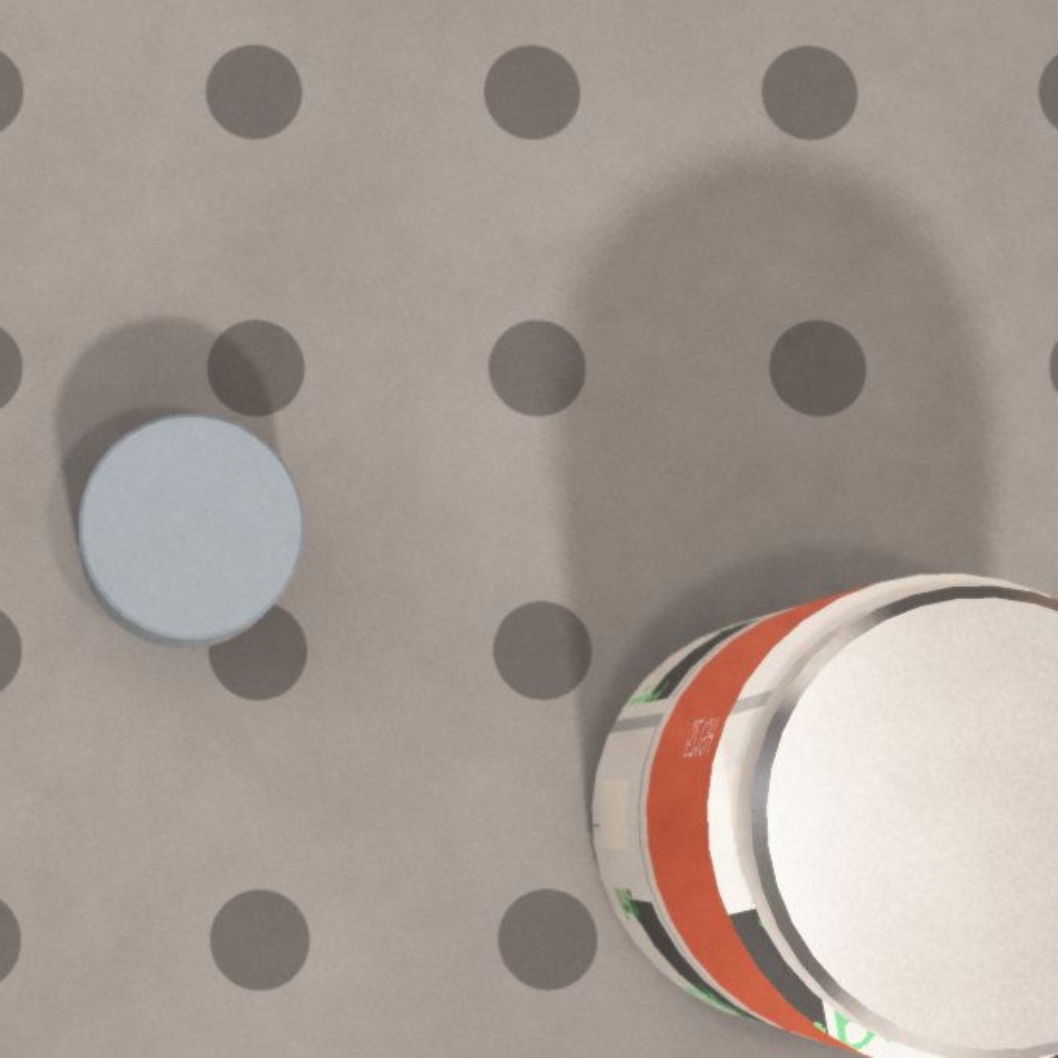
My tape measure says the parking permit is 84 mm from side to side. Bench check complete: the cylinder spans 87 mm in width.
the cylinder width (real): 87 mm.
